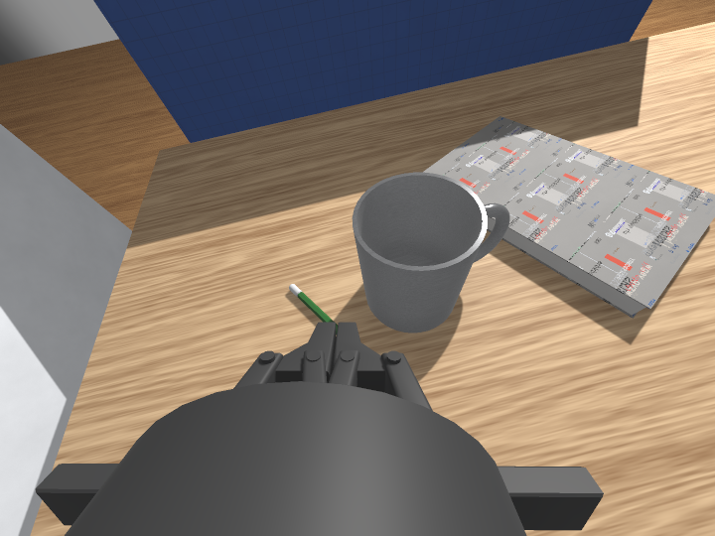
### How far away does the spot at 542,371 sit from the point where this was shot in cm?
About 21.1 centimetres.

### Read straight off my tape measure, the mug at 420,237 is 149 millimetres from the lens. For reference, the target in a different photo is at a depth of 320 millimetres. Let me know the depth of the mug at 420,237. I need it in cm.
The answer is 14.9 centimetres.

